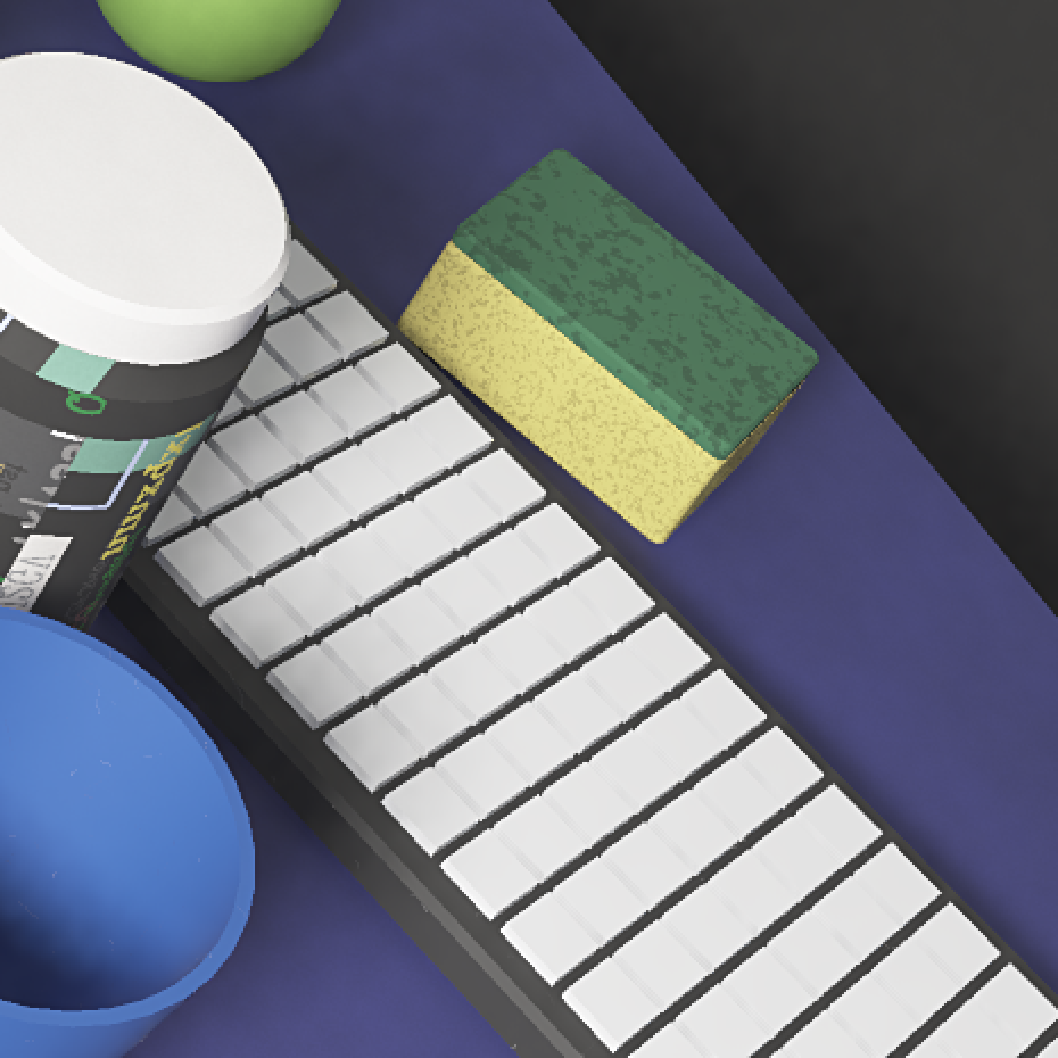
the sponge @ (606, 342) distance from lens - 88.9 centimeters
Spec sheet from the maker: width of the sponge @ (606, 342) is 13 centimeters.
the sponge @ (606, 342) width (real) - 13 centimeters
